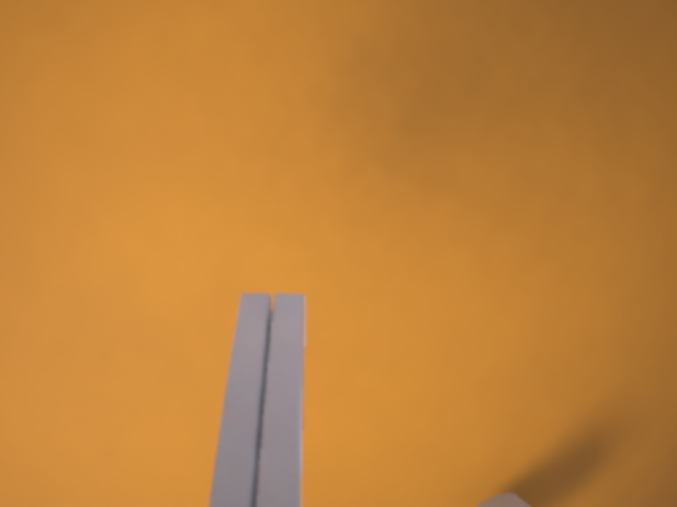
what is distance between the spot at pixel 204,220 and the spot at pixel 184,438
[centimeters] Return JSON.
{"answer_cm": 10.3}
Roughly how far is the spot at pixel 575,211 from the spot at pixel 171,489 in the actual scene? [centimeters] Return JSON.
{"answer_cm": 25.1}
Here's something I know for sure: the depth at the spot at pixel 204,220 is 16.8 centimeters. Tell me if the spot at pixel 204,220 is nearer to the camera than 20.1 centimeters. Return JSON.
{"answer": true}
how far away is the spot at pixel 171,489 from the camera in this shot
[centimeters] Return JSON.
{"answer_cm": 20.2}
